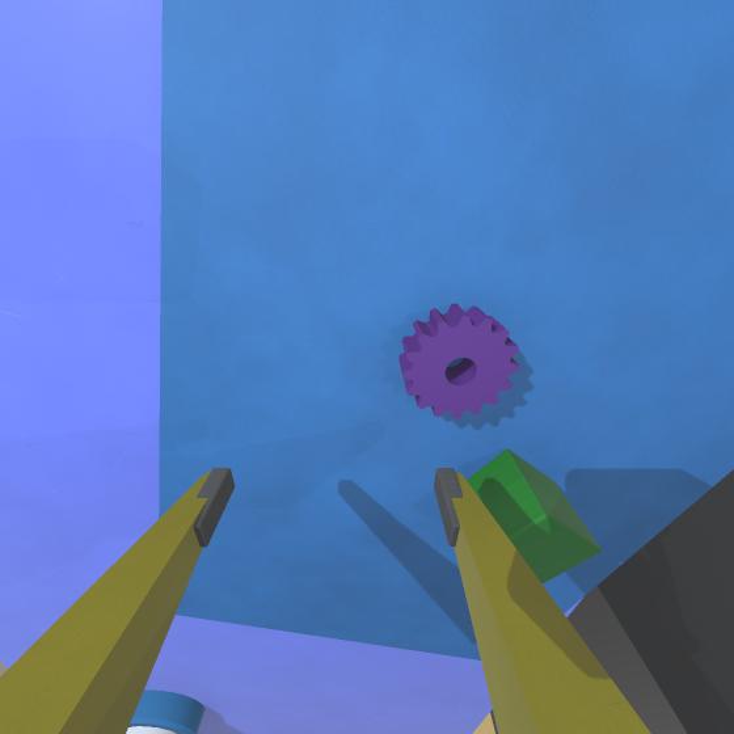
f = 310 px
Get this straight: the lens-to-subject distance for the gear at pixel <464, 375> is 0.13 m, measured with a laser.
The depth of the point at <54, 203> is 0.11 m.
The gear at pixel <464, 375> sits 0.13 m from the camera.
